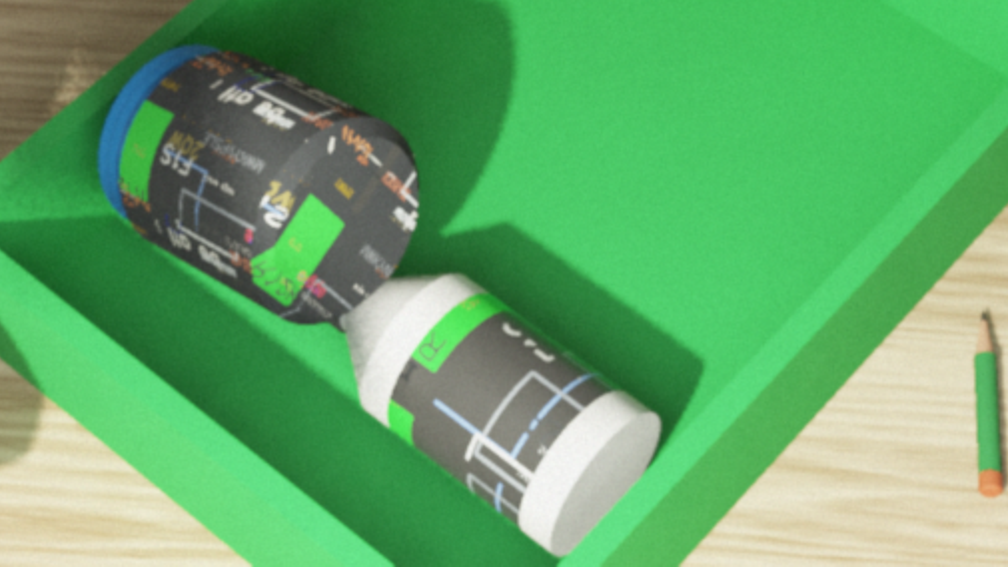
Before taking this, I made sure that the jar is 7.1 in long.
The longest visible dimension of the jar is 7.1 in.
